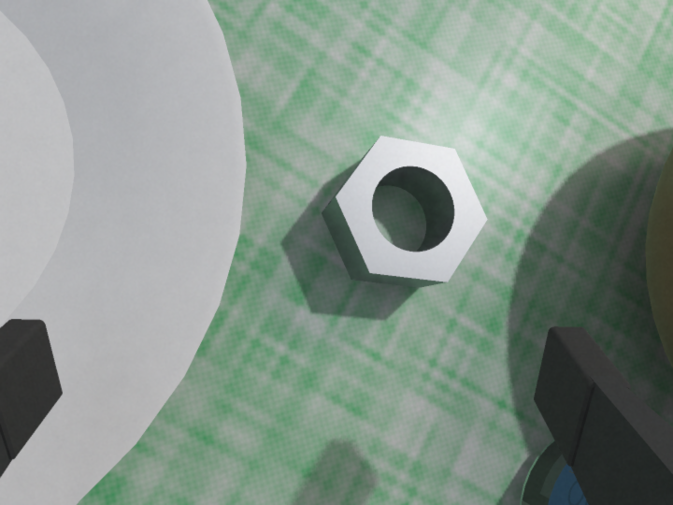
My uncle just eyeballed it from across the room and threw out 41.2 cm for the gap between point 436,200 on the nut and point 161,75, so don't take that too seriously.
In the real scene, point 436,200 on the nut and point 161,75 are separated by 8.5 cm, point to point.
